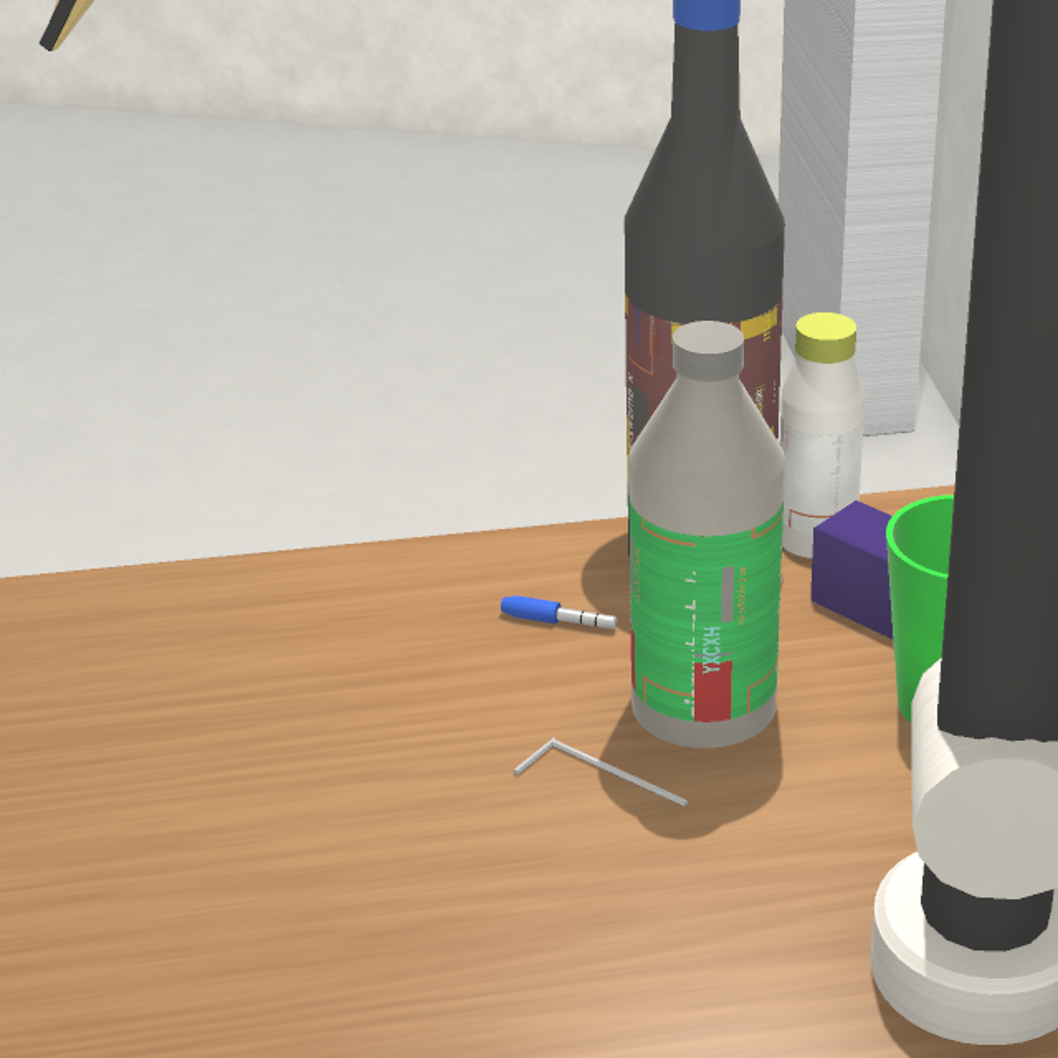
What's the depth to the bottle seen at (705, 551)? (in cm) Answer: 90.7
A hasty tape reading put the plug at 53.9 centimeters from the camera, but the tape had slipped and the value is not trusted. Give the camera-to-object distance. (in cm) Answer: 103.6
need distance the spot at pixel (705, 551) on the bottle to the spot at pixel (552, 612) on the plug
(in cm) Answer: 15.5
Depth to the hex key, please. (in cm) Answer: 94.8
